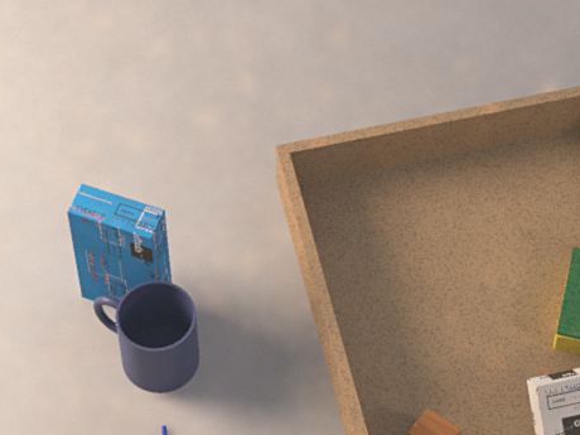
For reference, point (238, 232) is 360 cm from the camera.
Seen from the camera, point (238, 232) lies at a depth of 360 cm.
